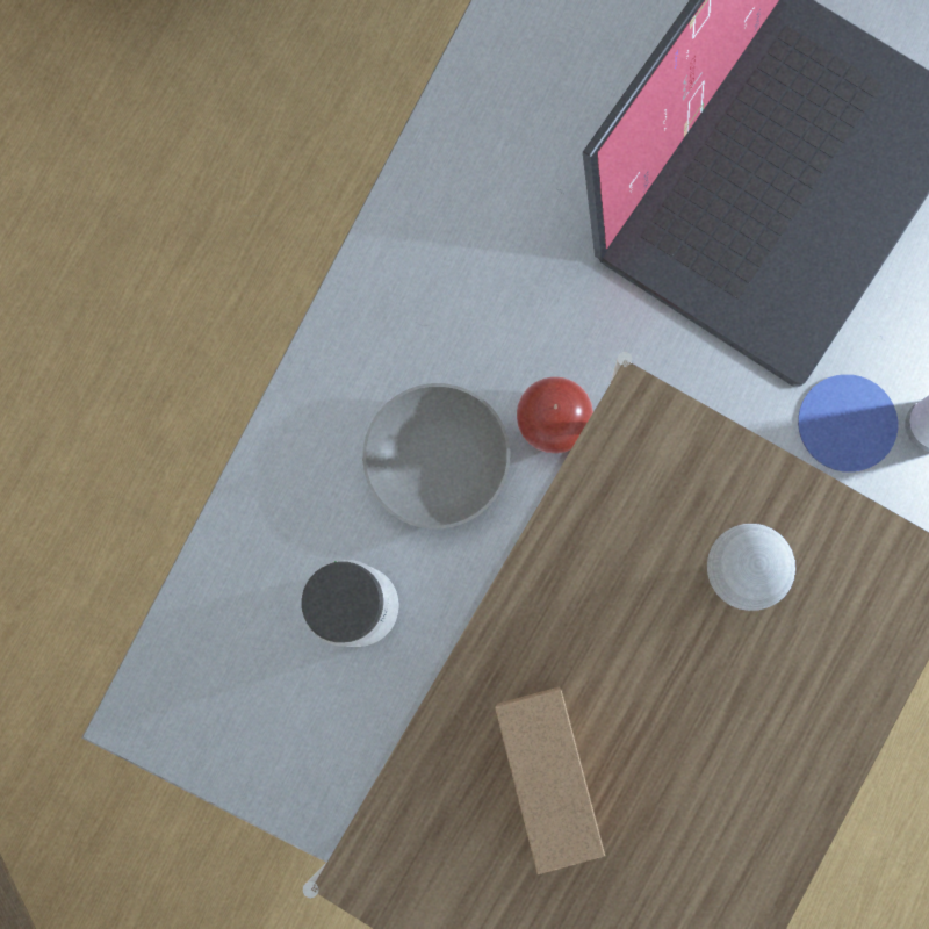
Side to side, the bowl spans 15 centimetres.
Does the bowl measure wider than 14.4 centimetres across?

yes

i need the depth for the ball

82.6 centimetres.

